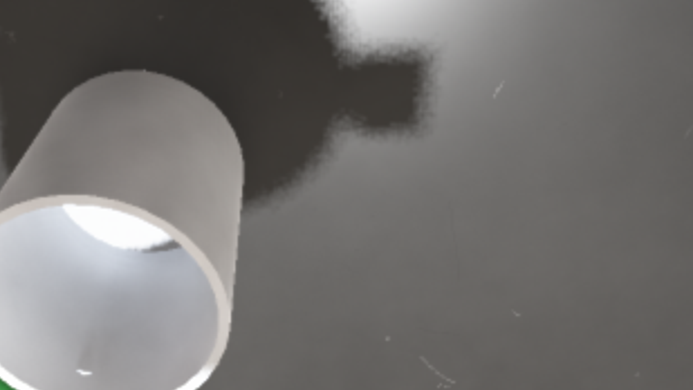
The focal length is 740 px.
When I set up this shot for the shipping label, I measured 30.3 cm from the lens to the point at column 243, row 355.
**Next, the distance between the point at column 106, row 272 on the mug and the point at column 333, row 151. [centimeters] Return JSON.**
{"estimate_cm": 9.1}

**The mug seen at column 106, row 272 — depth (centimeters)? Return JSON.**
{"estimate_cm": 25.3}

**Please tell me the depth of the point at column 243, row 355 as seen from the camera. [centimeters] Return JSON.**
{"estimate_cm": 30.3}

